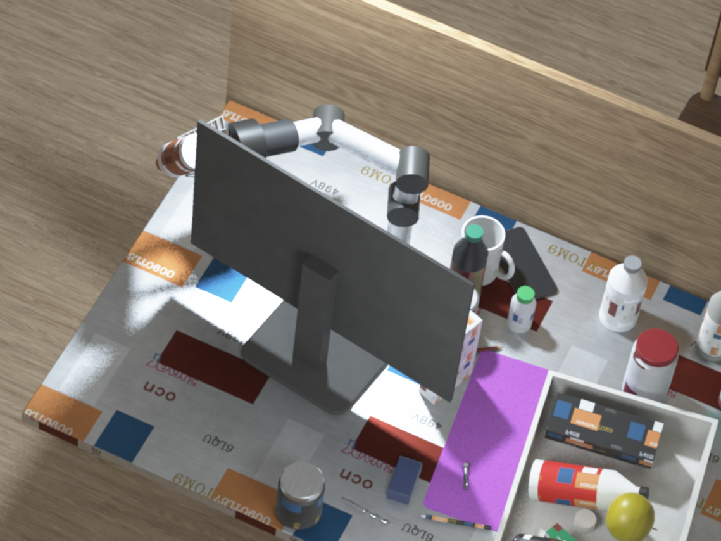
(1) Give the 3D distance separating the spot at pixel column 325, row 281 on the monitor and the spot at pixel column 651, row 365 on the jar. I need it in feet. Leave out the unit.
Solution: 1.9
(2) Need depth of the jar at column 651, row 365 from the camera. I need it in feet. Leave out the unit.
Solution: 15.5
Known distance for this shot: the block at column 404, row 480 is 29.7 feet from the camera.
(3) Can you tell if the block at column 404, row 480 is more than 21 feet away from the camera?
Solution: yes
